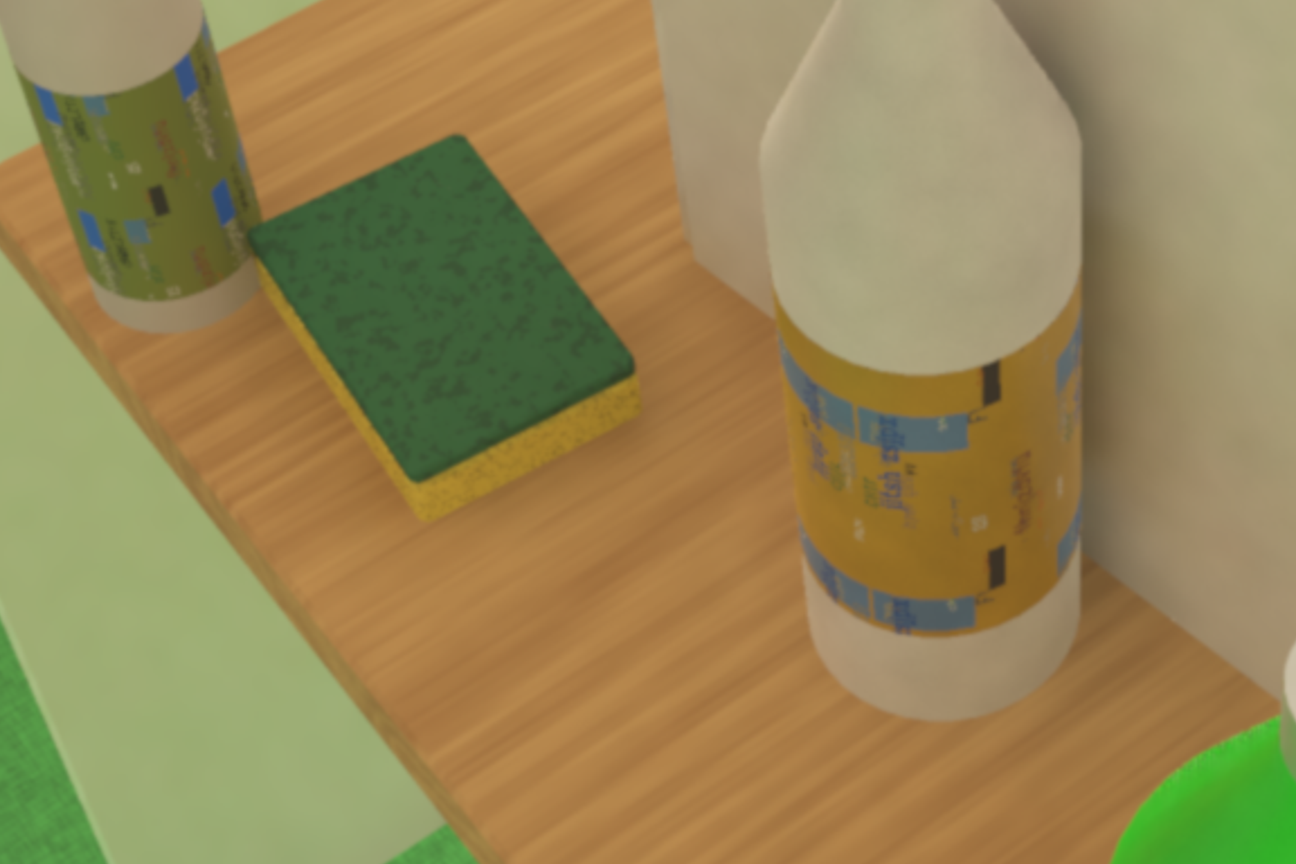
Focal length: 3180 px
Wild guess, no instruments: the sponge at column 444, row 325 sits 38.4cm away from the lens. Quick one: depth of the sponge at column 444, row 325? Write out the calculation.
Physical span ≈ 7.6 cm
Opposite edges: (335, 395), (549, 250)
Apparent span = √((549 - 335)² + (395 - 250)²) = 258 px
Depth = focal length · physical span / apparent span = 3180 · 7.6 / 258 = 93.7 cm
